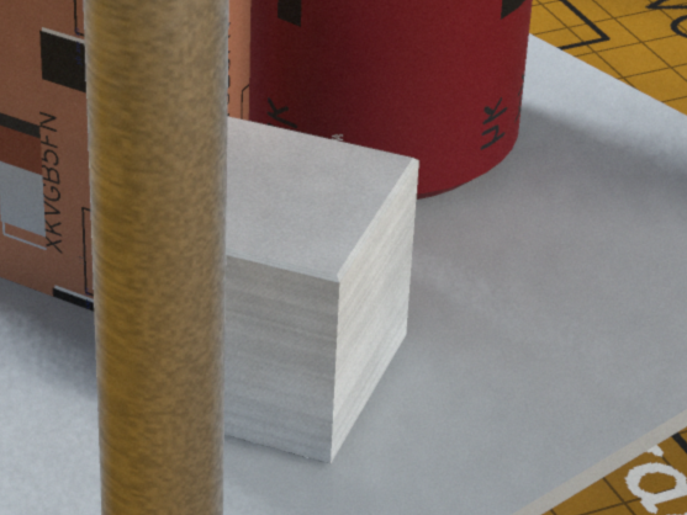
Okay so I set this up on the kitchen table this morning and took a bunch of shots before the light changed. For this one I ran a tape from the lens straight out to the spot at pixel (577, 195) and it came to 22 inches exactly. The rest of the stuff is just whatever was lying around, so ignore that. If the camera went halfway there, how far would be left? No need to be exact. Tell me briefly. Going by the figure you gave, it's 11 inches.
